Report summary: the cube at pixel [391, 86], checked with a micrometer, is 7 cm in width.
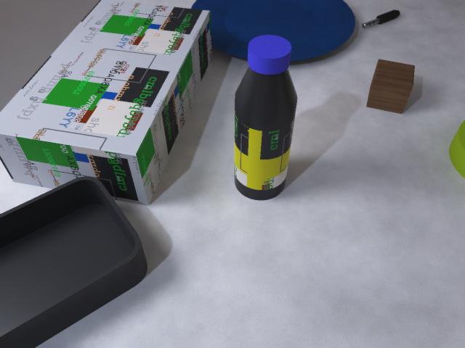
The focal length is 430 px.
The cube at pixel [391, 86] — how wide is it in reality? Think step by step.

Actual size ≈ 7.0 cm (as stated)
No estimate is needed, so the answer is 7.0 cm.
